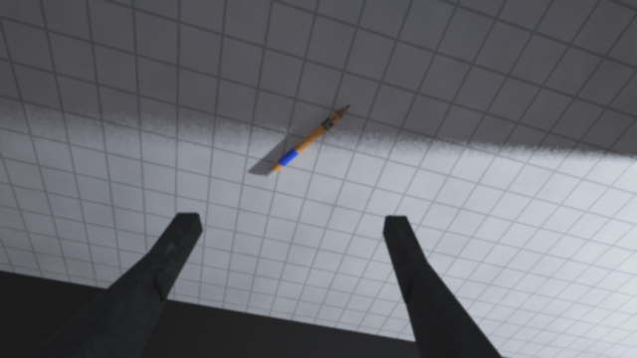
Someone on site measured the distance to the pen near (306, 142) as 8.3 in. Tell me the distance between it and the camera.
8.3 in.
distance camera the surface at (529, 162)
8.9 in.
